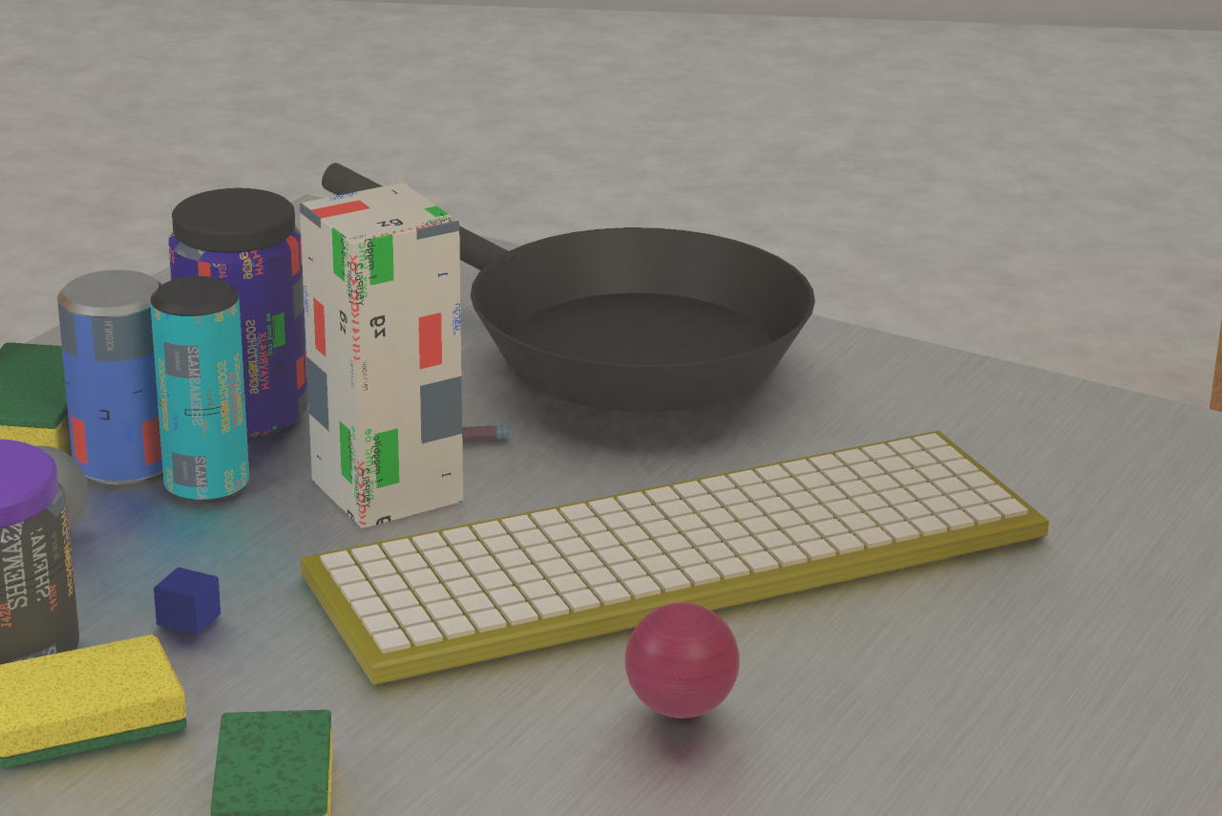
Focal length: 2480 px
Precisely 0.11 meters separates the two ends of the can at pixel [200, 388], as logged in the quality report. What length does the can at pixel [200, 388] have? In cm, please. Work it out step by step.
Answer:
Real size = 11.0 cm (your figure)
No estimate is needed, so the answer is 11.0 cm.
